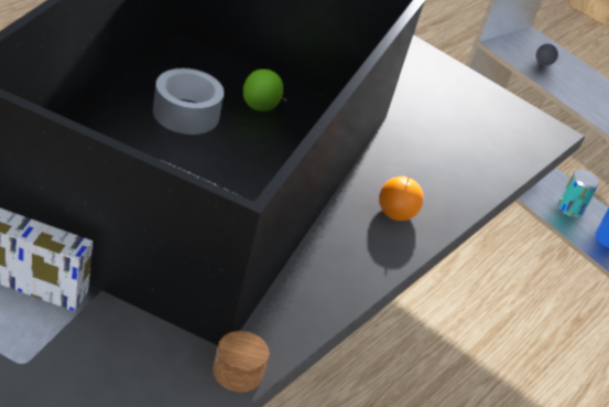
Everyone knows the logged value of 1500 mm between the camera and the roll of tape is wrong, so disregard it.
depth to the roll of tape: 1522 mm
